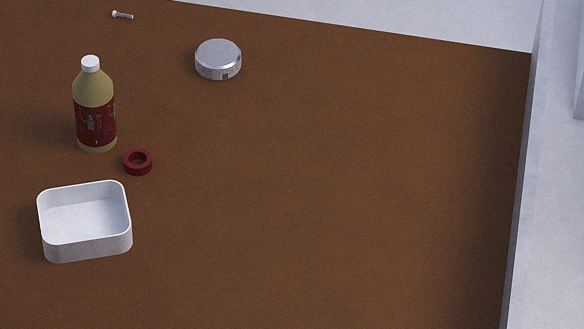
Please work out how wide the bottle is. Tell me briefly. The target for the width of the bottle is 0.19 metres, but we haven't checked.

The width of the bottle is 0.07 metres.

